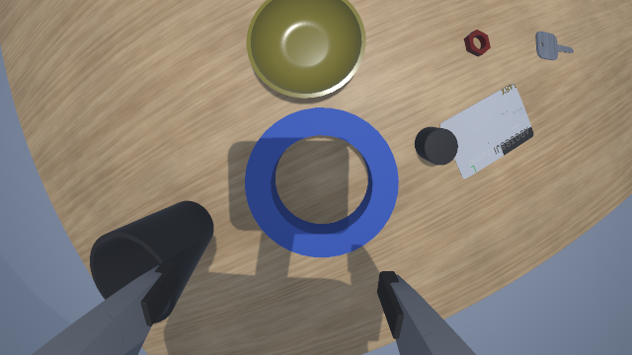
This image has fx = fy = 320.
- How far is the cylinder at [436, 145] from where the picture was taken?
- 224 mm
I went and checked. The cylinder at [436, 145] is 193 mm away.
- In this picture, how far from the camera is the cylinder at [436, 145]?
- 193 mm
